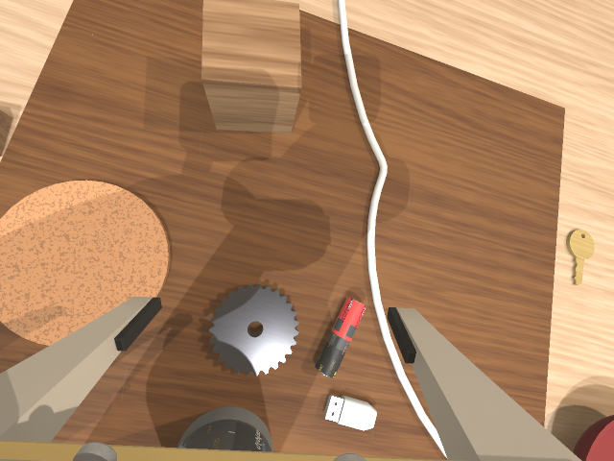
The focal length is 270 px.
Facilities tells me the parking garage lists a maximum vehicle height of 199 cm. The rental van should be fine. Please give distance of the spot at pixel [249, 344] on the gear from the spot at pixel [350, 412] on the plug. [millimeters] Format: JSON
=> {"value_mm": 79}
